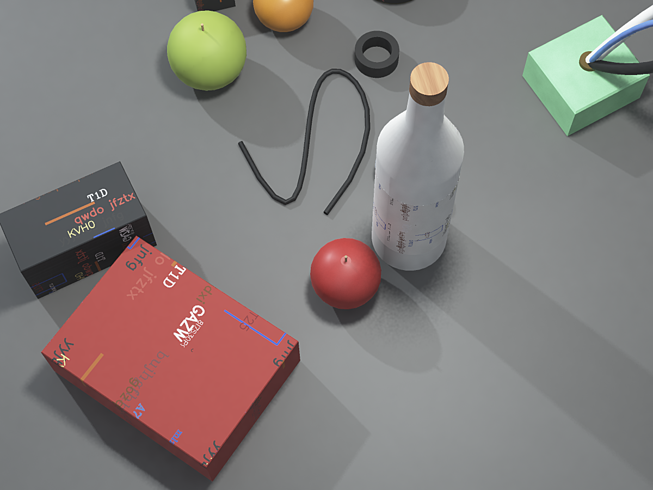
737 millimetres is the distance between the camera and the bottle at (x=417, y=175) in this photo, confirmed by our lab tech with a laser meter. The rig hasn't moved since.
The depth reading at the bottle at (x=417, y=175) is 737 millimetres.
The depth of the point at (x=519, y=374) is 834 millimetres.
